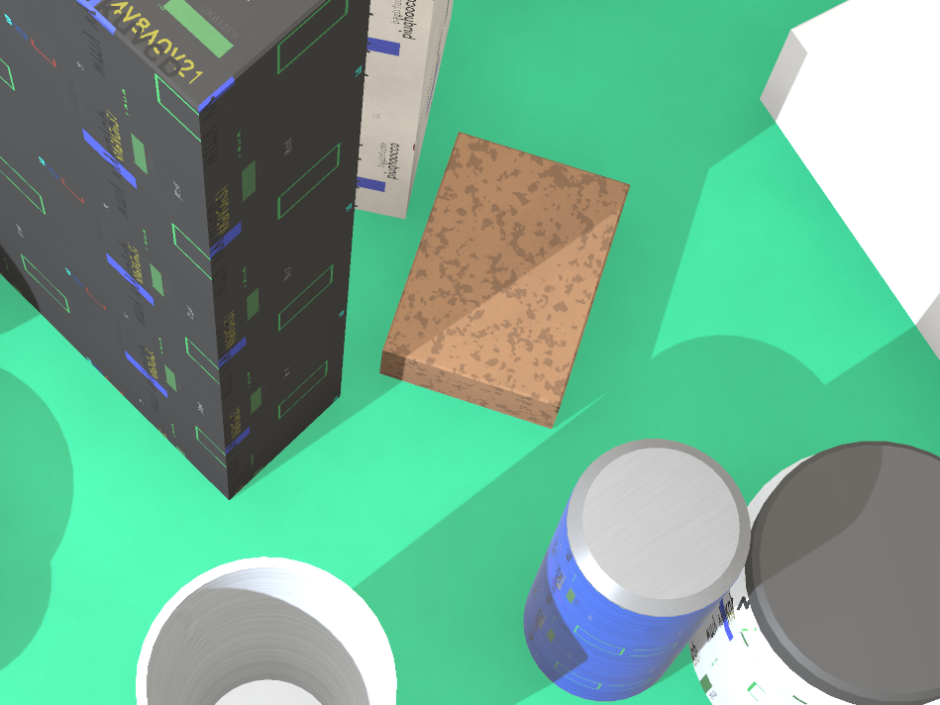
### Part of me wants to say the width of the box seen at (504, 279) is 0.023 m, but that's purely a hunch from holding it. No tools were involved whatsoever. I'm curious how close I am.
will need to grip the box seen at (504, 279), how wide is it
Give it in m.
0.063

